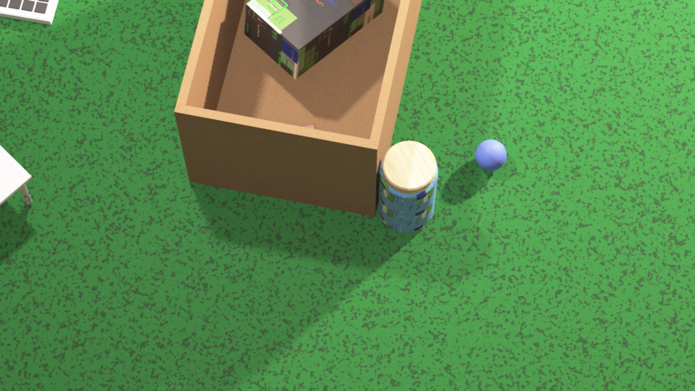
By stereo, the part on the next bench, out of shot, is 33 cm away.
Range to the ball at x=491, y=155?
approximately 235 cm

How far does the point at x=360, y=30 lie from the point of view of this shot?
approximately 247 cm

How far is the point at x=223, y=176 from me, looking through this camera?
approximately 234 cm

